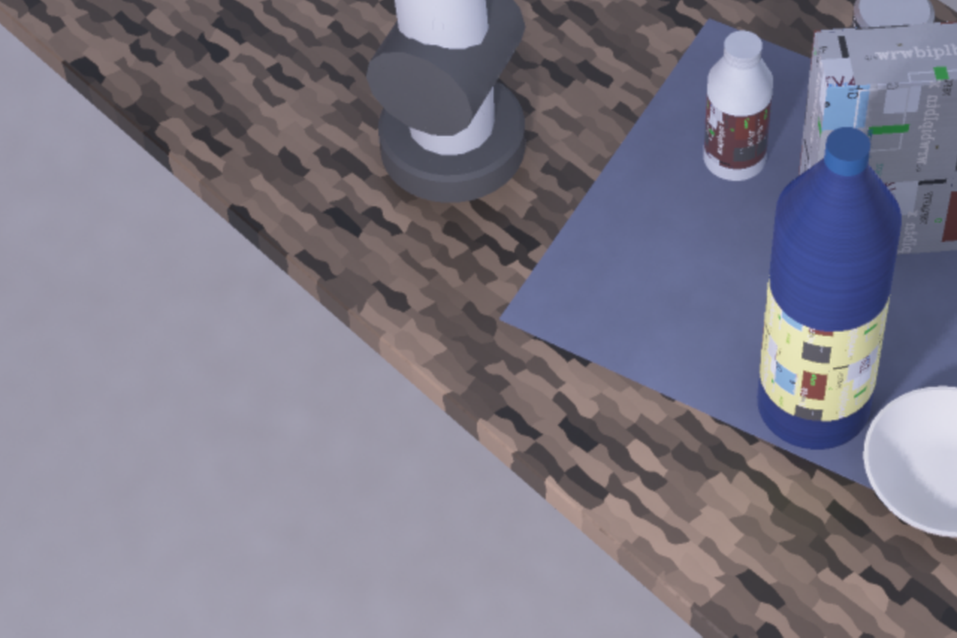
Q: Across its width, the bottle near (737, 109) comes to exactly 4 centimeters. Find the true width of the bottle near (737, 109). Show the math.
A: True span = 4.0 cm (given)
No estimate is needed, so the answer is 4.0 cm.
